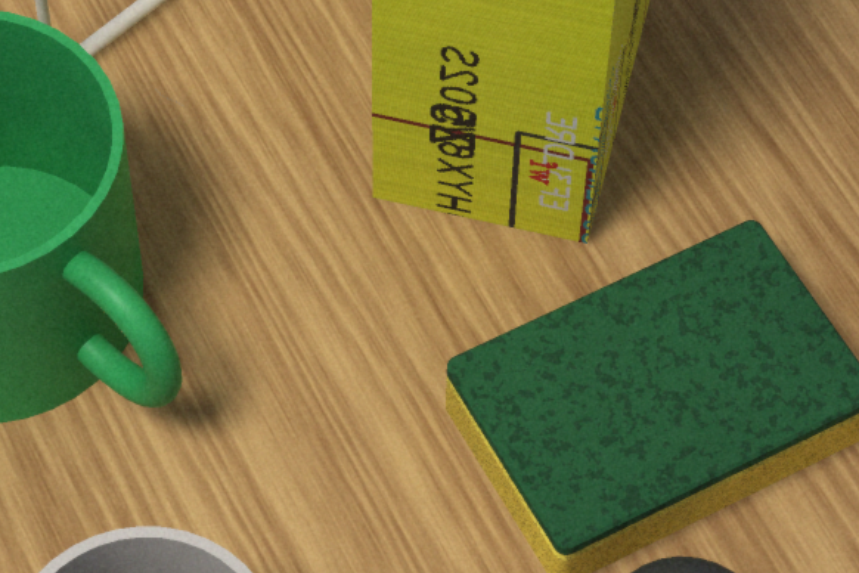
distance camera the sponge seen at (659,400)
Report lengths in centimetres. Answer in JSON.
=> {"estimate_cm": 79.7}
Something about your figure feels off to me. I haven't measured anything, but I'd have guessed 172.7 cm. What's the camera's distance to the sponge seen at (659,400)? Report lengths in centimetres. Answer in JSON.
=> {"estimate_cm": 79.7}
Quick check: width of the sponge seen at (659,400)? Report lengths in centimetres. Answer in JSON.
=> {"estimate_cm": 7}
